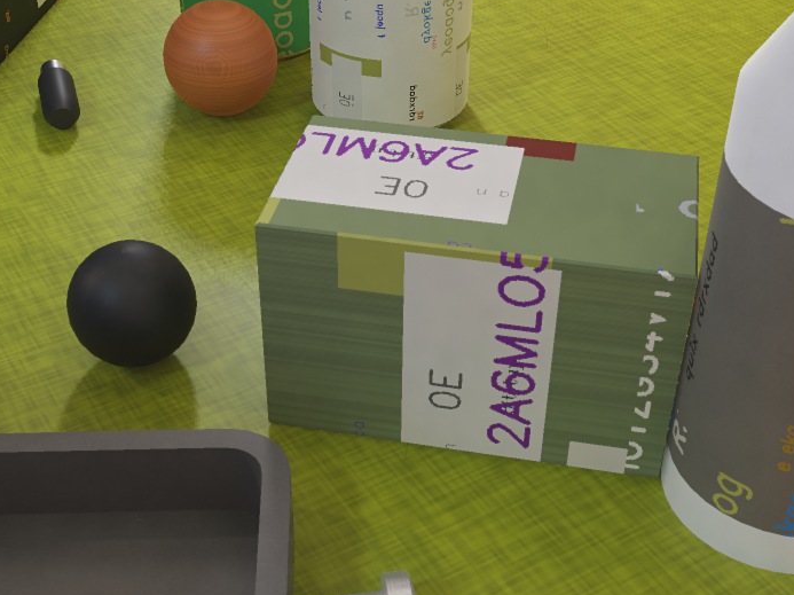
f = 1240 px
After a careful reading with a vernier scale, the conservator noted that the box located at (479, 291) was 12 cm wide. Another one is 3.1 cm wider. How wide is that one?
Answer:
15.1 cm
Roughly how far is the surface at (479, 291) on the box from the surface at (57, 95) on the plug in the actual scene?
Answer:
26.3 cm
